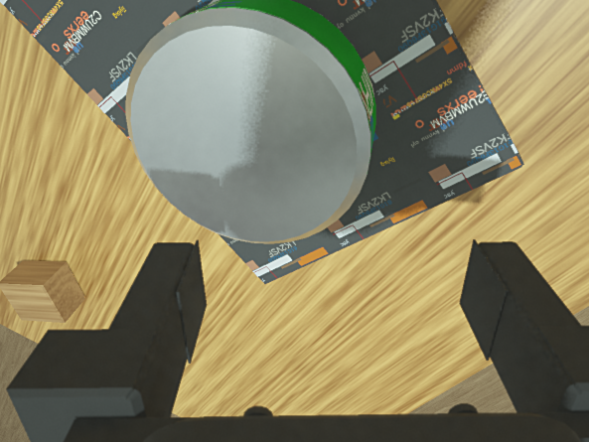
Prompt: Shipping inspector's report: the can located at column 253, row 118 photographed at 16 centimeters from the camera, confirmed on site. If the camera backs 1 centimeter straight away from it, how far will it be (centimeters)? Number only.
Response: 17

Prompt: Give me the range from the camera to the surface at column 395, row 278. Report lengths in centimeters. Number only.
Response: 25.5

